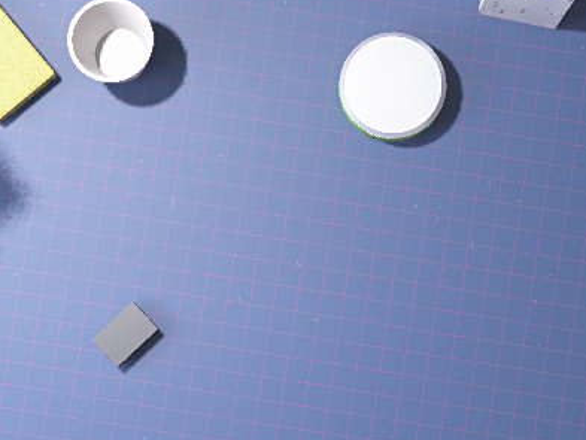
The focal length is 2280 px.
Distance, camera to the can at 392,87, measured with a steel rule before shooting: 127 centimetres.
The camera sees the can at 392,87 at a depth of 127 centimetres.
